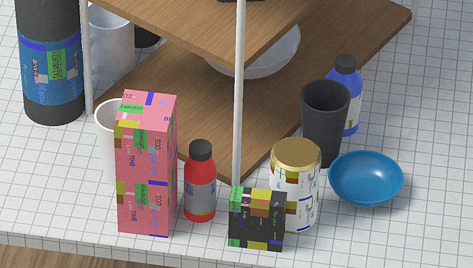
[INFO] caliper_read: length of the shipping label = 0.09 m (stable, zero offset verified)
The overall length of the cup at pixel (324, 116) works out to 0.13 m.
